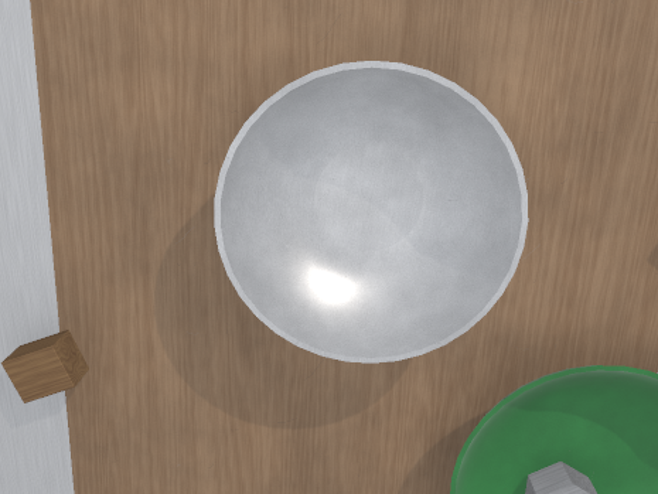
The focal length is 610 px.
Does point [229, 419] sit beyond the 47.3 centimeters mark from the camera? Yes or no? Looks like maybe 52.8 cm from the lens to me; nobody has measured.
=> No
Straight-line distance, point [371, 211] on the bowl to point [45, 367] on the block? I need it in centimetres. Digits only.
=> 20.3
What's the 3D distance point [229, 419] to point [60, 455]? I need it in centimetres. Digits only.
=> 11.1
